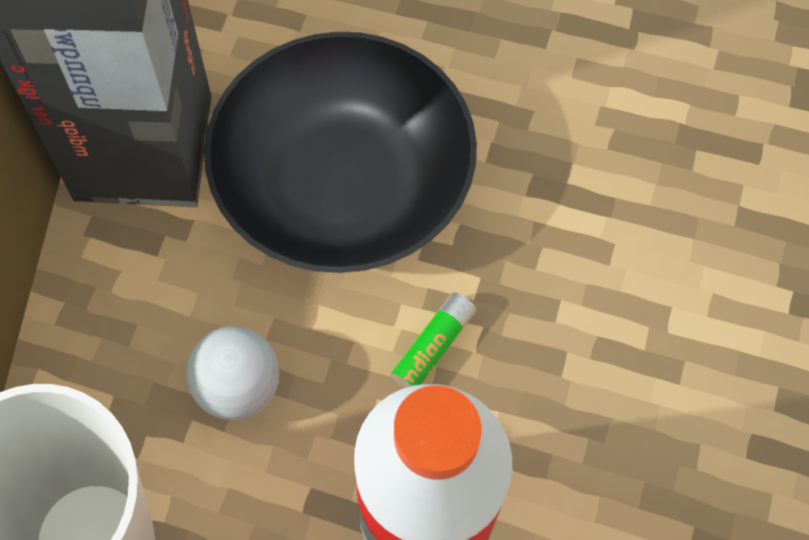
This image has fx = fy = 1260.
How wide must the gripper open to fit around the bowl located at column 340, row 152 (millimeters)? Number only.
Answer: 131
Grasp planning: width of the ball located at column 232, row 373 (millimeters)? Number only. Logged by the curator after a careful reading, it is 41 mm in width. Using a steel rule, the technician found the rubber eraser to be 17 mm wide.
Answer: 41
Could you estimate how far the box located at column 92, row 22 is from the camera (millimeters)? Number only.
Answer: 488
